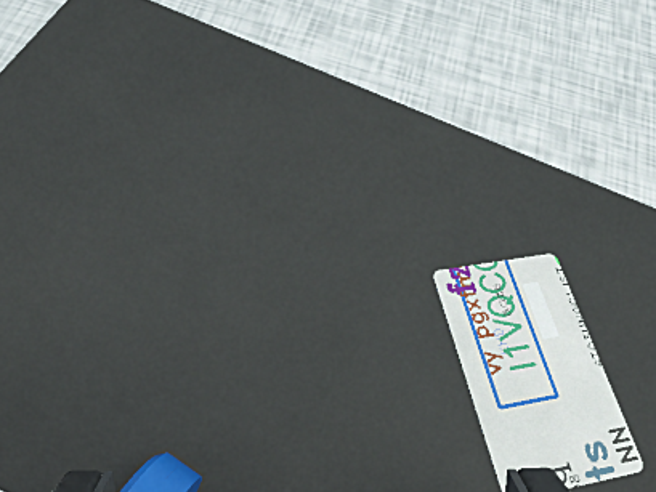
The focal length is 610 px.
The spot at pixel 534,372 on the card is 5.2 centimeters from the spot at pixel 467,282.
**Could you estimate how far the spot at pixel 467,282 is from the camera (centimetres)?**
30.5 centimeters

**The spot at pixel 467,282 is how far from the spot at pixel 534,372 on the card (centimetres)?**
5.2 centimeters

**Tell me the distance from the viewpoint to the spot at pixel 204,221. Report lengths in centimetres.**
30 centimeters

